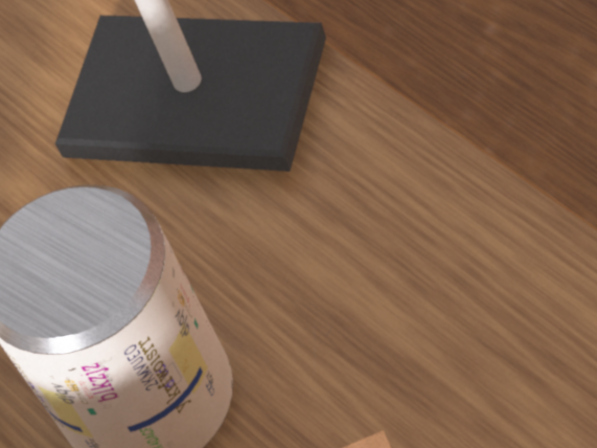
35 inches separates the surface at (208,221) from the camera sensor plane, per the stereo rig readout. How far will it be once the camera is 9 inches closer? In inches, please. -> 26 inches
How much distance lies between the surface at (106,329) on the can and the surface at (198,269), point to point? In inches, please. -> 5.9 inches
